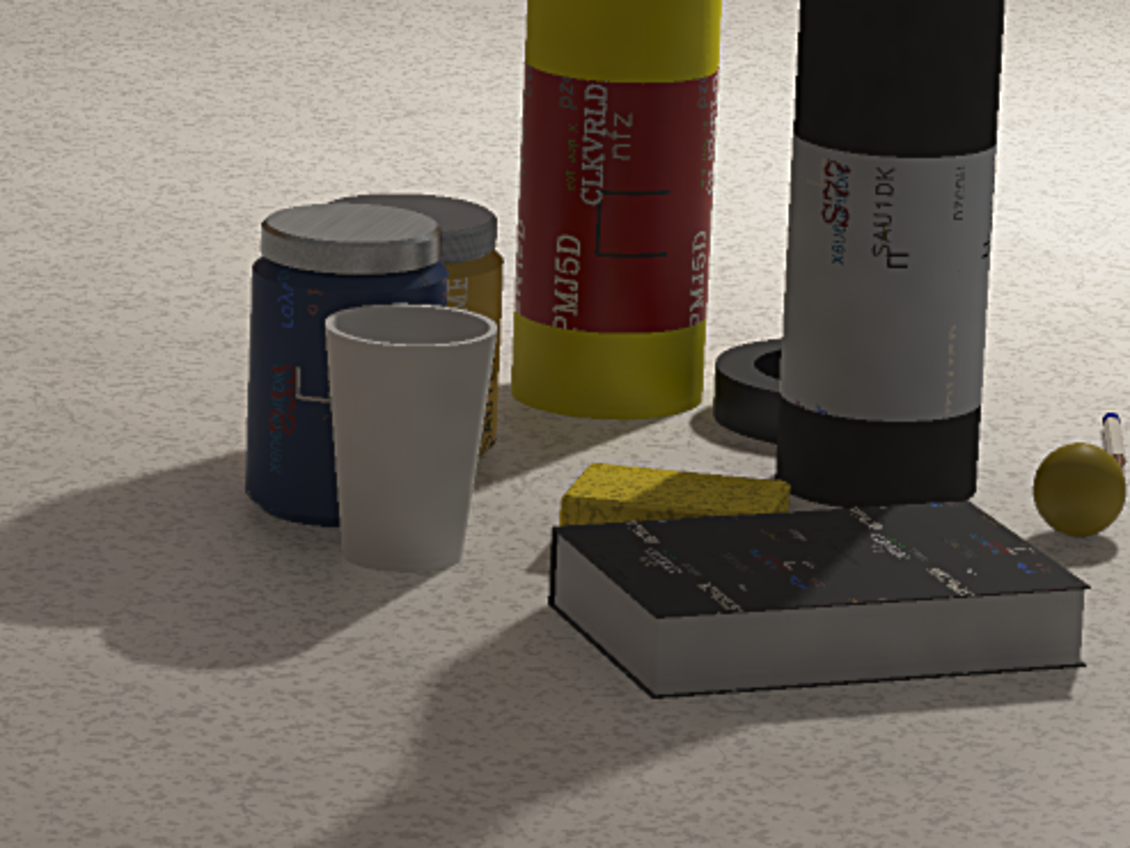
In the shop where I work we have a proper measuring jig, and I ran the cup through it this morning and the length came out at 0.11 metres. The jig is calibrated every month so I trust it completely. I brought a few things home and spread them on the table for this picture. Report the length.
0.11 metres.

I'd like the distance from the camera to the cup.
2.13 metres.

